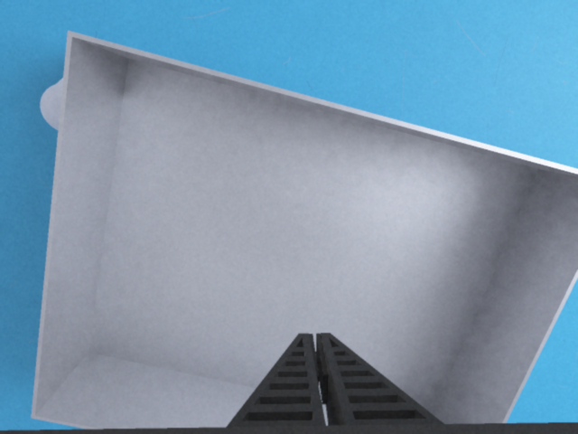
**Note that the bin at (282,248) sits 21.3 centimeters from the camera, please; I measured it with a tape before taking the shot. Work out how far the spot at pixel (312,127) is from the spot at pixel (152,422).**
roughly 17.7 centimeters

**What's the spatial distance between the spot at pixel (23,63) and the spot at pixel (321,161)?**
roughly 16.2 centimeters

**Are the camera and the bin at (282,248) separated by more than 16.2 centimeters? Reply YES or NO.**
YES

